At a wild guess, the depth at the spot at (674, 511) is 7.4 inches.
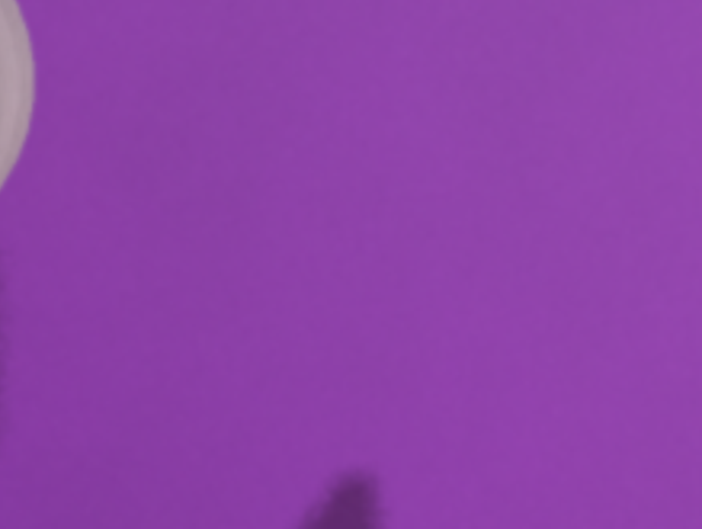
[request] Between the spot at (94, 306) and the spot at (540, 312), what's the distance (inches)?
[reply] approx. 2.6 inches
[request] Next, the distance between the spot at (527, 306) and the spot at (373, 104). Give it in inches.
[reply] approx. 1.5 inches
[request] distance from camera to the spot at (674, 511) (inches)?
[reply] approx. 9.4 inches
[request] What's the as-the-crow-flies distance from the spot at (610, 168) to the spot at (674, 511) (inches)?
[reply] approx. 2.1 inches
